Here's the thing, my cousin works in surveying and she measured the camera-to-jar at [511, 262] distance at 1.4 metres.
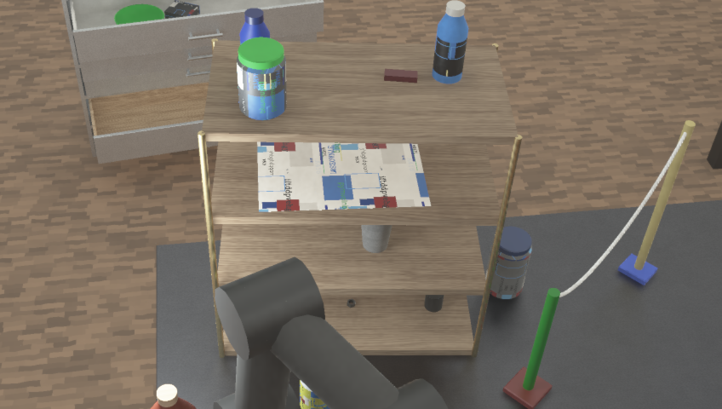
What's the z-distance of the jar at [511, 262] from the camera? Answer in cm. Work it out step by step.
Depth = 140.0 cm (your figure)
No estimate is needed, so the answer is 140.0 cm.
